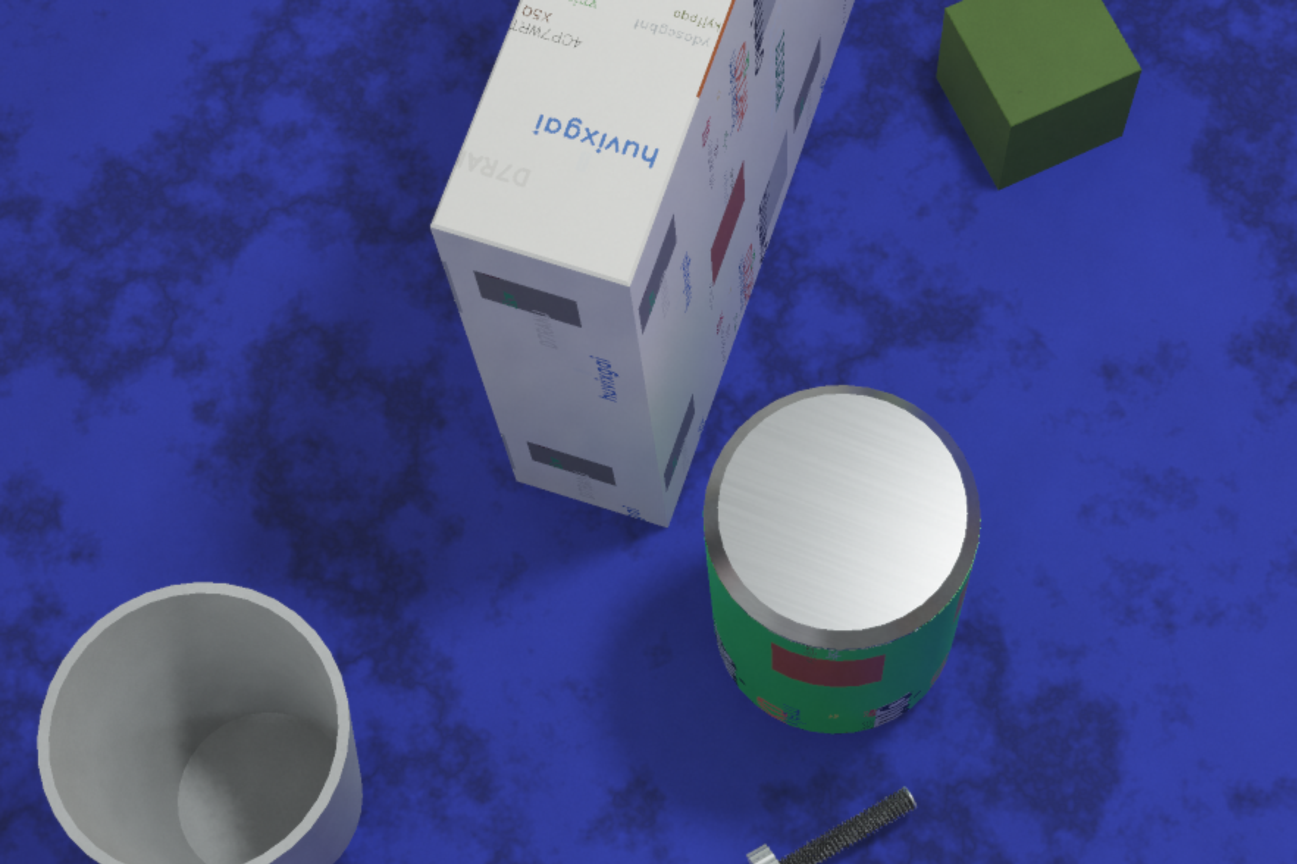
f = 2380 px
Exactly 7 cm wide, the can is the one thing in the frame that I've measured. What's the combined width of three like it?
21 cm
